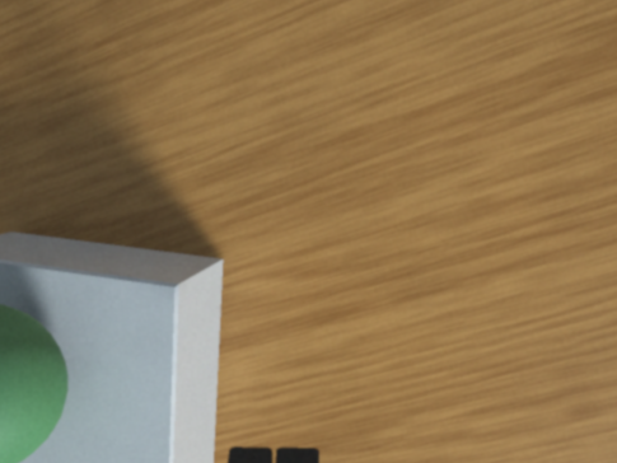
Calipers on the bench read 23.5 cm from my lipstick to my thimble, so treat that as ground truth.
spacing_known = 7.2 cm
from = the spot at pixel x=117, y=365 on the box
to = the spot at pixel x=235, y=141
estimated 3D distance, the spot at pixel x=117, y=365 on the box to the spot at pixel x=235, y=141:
7.2 cm
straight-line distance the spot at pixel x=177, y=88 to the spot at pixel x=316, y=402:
10.4 cm
